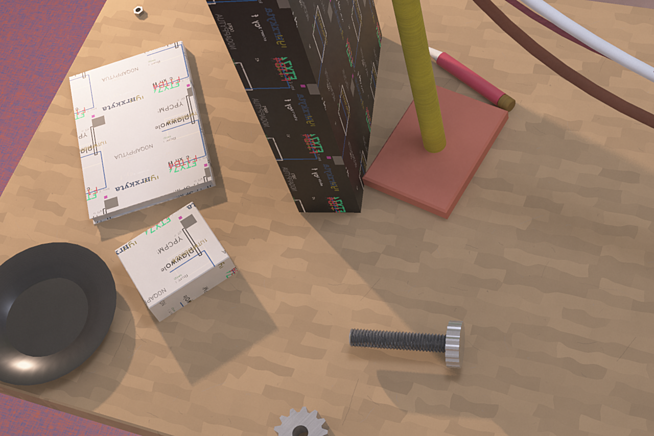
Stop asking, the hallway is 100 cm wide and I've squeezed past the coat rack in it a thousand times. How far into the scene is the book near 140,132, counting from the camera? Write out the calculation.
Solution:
True size ~ 12.5 cm
Endpoints: (79, 145), (200, 118)
Size in pixels = sqrt((200 - 79)**2 + (145 - 118)**2) = 124 px
Focal length ~ 1080 px
Distance from the camera = focal length * true size / size in pixels = 1080 * 12.5 / 124 = 108.9 cm
